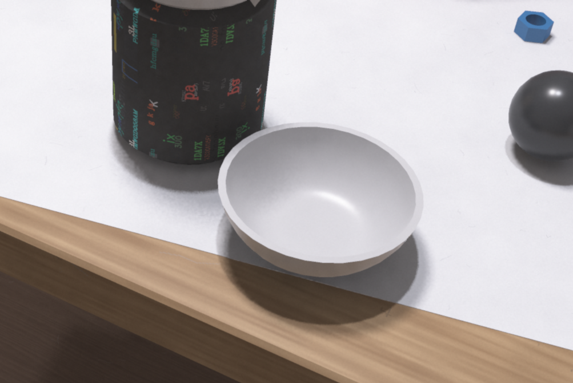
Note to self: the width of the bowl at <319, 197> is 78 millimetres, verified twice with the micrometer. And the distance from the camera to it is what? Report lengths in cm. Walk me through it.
True span = 7.8 cm (given)
Endpoints: (219, 174), (417, 224)
Apparent span = √((417 - 219)² + (224 - 174)²) = 204 px
Focal length ≈ 1020 px
Depth = focal length × true span / apparent span = 1020 × 7.8 / 204 = 39.0 cm
